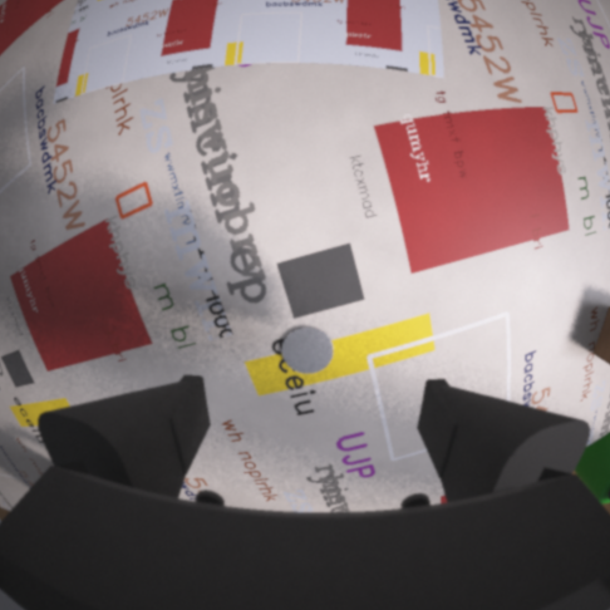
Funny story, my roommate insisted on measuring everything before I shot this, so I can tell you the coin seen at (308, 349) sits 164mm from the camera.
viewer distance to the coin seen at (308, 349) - 164mm
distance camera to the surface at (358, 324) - 162mm
